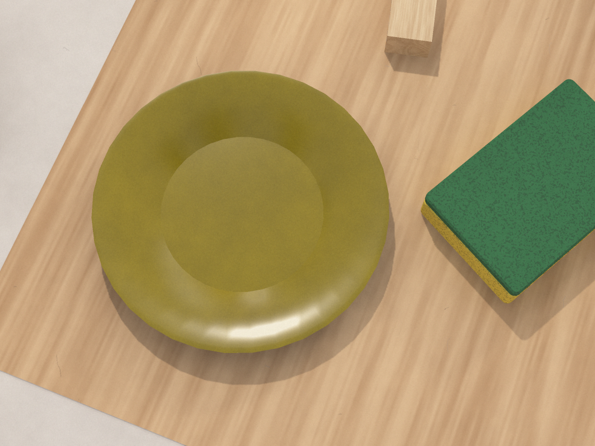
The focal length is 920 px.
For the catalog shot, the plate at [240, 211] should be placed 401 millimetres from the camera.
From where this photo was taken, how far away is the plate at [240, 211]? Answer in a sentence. The range from the camera to the plate at [240, 211] is 496 millimetres.
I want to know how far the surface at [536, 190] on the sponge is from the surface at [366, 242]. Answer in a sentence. The direct distance between the surface at [536, 190] on the sponge and the surface at [366, 242] works out to 92 millimetres.
